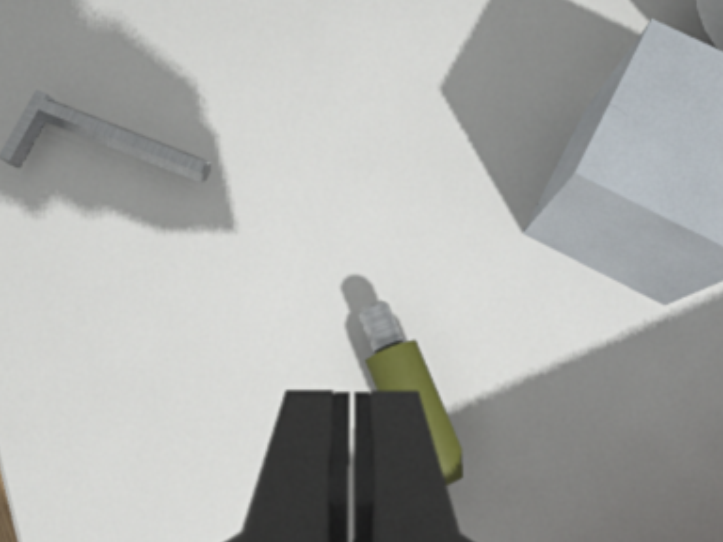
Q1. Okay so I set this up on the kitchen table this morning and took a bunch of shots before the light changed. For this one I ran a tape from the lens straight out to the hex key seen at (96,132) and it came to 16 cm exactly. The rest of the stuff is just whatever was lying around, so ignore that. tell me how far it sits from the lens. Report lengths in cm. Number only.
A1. 16

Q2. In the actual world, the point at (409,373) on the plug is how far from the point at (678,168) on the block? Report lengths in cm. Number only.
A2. 6.6

